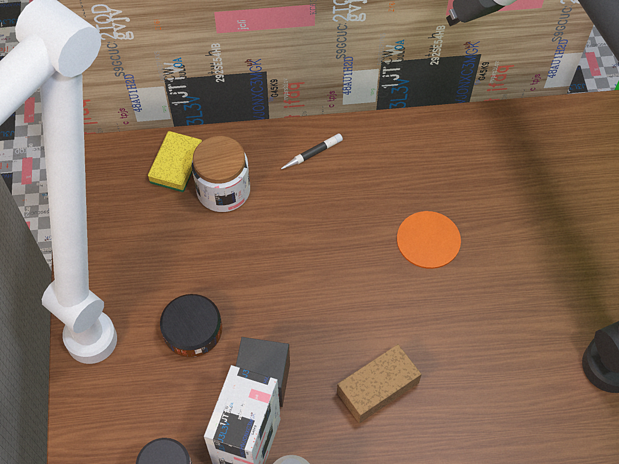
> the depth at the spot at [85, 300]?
Approx. 124.3 cm.
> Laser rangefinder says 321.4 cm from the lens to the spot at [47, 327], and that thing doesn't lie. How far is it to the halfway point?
160.7 cm.
